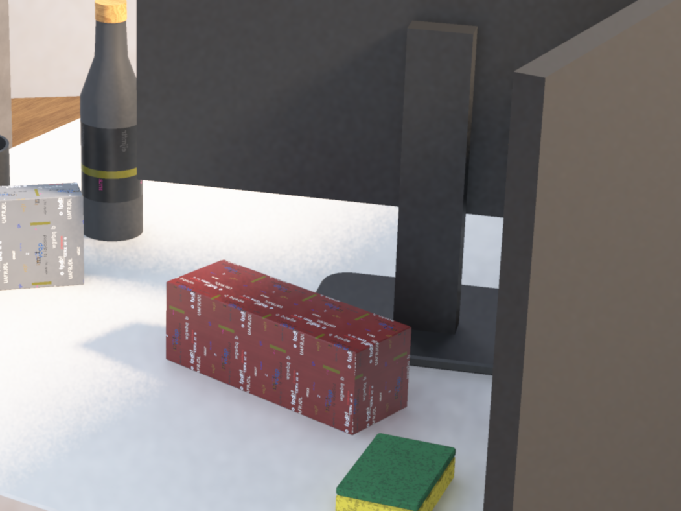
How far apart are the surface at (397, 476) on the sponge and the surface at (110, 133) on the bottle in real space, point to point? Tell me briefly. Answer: 2 ft or so.
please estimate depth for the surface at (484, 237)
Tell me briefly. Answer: 7 ft from the camera.
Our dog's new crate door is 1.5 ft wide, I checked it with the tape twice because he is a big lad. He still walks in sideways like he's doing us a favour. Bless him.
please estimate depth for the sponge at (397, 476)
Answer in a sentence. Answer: I'd say 5 ft.
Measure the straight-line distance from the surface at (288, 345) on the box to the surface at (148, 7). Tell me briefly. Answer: Around 1 ft.
